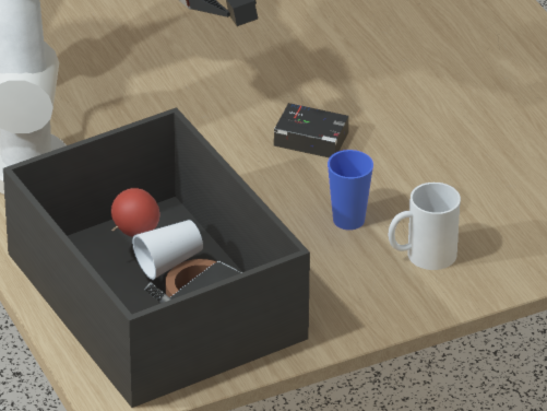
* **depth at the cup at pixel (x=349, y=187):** 469 cm.
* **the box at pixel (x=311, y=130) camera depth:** 489 cm.
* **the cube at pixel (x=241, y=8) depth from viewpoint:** 462 cm.
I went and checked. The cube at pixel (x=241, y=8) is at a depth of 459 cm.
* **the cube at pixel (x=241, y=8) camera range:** 459 cm.
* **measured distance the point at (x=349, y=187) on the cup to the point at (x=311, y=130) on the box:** 23 cm.
